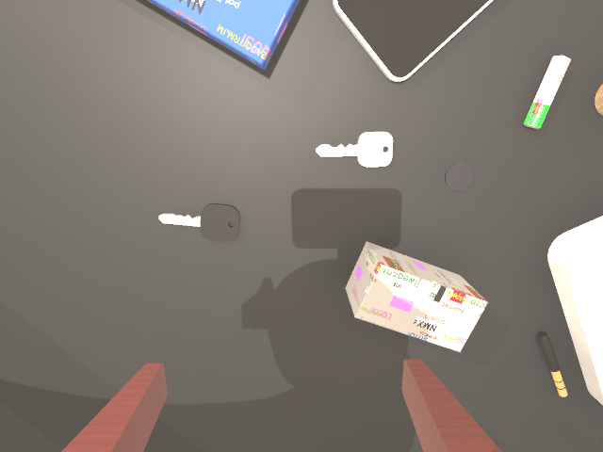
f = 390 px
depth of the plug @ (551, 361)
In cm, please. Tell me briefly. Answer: Depth: 30.5 cm.
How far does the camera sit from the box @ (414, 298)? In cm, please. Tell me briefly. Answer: The box @ (414, 298) sits about 24.6 cm away.
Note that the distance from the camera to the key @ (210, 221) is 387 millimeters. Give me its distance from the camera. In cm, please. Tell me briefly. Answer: It's 38.7 cm away.
